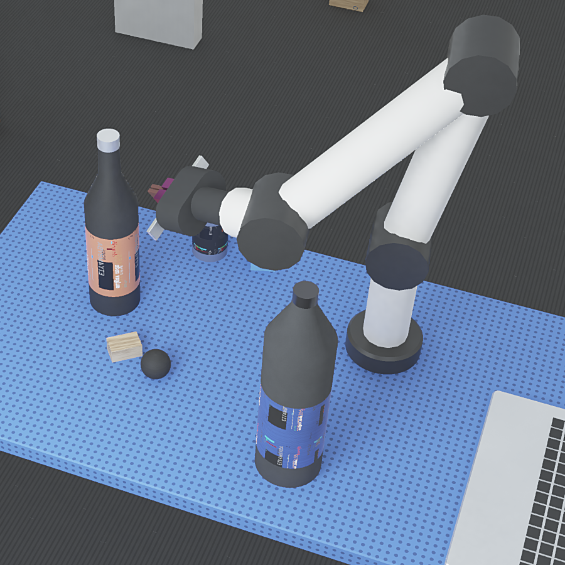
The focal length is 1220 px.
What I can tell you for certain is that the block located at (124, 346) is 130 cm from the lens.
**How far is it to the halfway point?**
65 cm

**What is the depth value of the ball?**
Approx. 127 cm

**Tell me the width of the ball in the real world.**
Approx. 3 cm

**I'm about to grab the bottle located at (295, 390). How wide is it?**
Approx. 6 cm

